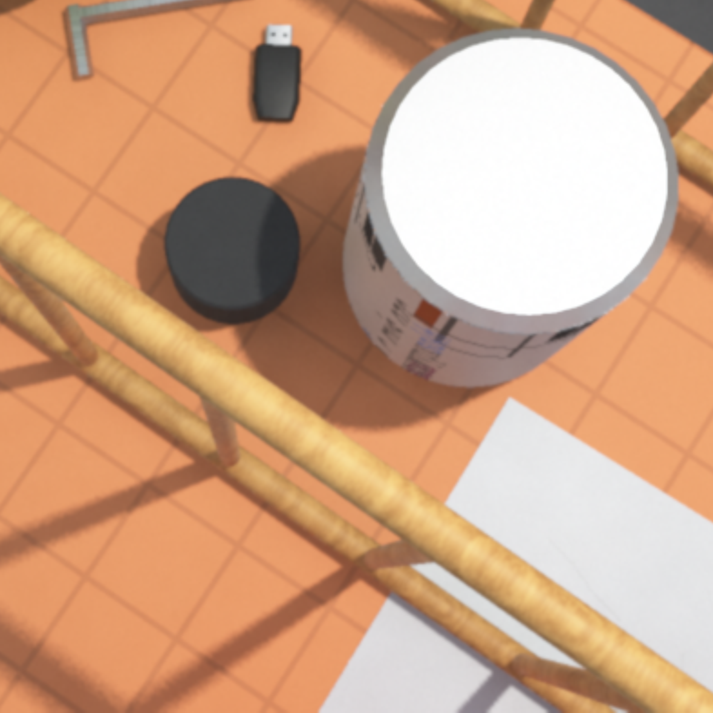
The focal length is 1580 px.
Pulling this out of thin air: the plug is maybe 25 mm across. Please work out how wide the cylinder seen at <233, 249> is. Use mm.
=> 38
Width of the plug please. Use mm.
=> 14
